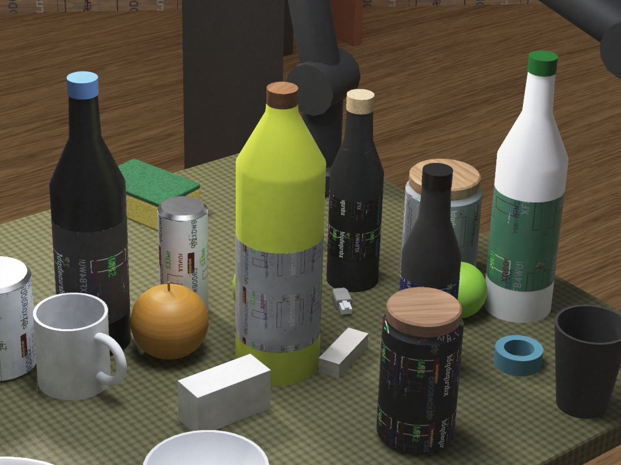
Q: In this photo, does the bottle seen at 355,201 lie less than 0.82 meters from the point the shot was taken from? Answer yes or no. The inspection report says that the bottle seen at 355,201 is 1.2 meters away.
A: No
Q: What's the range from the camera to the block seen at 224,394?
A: 1.06 meters
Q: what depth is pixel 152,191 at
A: 1.33 meters
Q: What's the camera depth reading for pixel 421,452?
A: 1.04 meters
